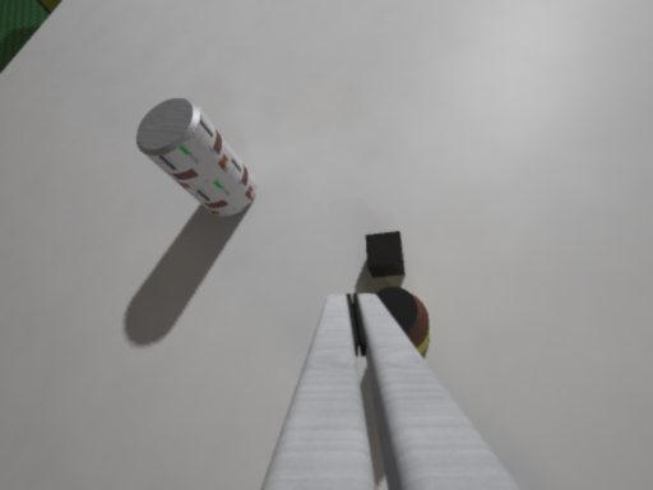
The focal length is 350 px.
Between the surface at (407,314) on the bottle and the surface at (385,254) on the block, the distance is 97 mm.
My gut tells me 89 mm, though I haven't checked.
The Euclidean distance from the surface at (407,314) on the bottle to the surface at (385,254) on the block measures 97 mm.
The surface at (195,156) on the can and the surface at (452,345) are 278 mm apart.
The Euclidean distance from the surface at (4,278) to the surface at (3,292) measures 22 mm.
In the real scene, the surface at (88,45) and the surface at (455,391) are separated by 841 mm, point to point.
